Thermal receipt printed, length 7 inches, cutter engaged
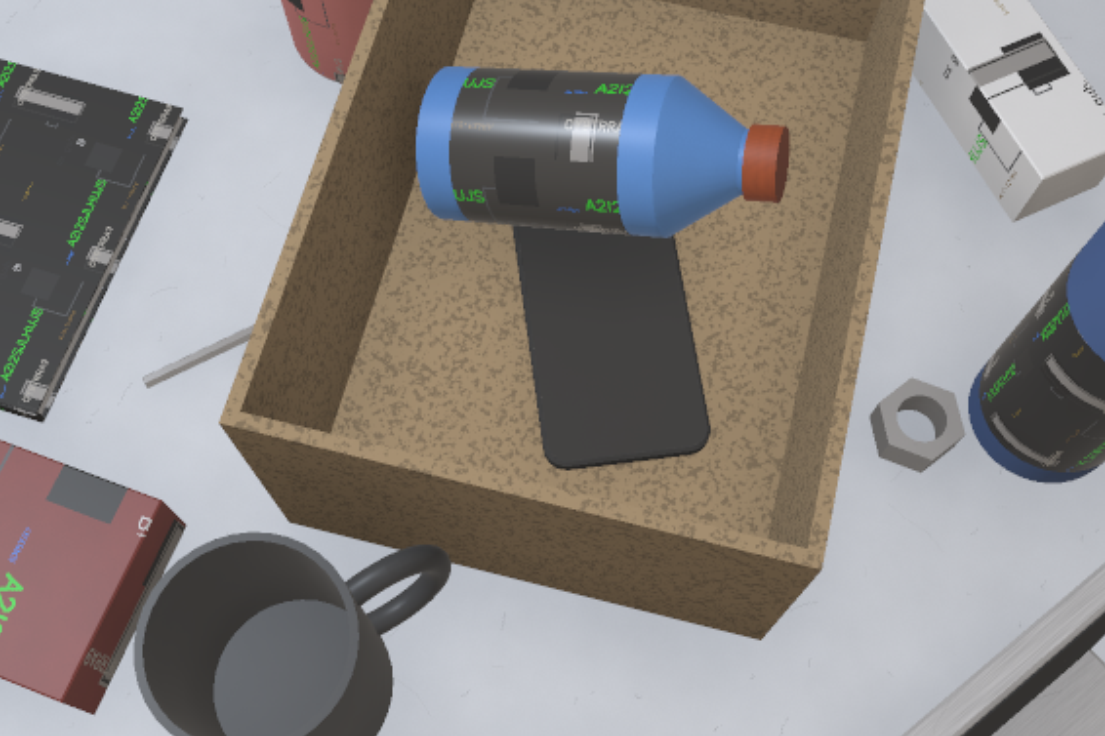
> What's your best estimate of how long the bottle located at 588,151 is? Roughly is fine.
6 inches.
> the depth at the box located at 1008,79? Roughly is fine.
22 inches.
